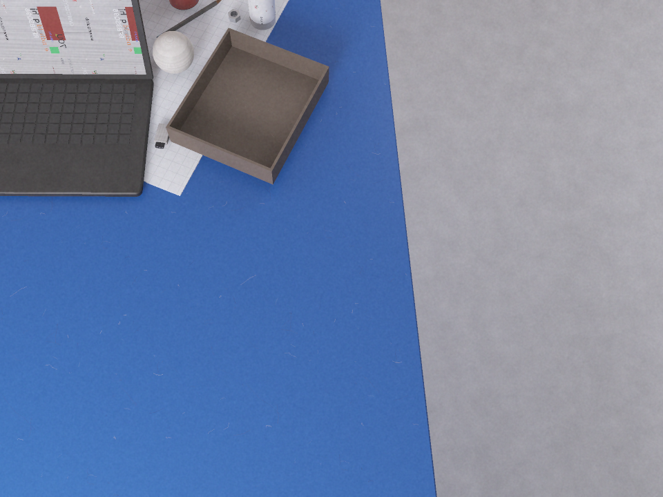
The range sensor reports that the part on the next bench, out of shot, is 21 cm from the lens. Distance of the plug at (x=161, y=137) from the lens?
about 108 cm

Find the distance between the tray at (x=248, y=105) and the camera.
about 112 cm

